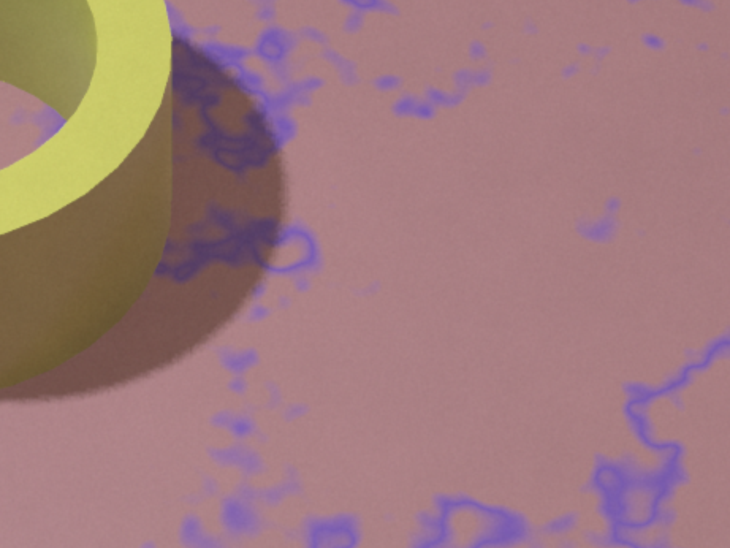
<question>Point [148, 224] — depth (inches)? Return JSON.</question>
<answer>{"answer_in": 29.2}</answer>
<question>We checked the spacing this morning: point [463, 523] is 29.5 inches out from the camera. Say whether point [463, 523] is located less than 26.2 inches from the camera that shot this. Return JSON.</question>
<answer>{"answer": false}</answer>
